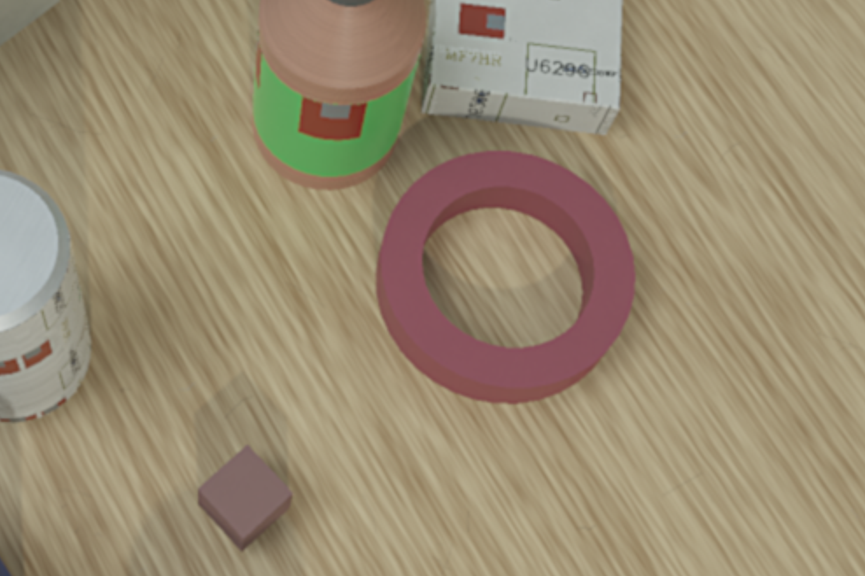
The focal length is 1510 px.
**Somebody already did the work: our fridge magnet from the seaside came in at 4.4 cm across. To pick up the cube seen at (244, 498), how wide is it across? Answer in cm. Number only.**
3.1

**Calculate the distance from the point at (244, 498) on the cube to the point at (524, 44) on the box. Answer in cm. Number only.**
25

